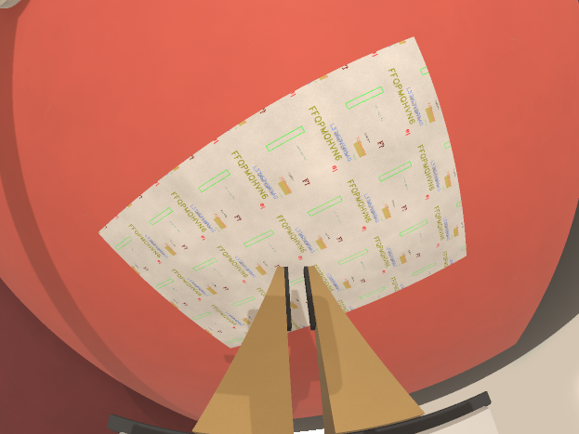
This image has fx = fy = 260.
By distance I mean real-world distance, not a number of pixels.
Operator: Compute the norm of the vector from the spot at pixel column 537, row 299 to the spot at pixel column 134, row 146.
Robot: About 624 mm apart.
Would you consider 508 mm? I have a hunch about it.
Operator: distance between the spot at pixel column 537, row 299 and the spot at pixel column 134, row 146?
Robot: It comes to 624 mm.
